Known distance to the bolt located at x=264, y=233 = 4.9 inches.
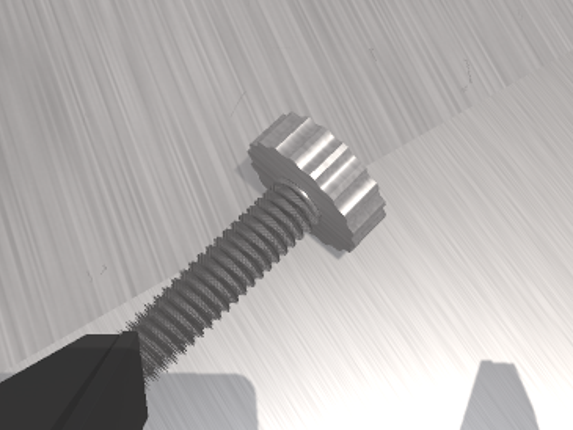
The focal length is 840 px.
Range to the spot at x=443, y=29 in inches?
approx. 6.2 inches
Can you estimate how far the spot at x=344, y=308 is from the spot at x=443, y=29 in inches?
approx. 2.3 inches
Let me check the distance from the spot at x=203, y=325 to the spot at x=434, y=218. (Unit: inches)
approx. 1.7 inches
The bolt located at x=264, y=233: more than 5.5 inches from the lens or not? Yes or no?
no
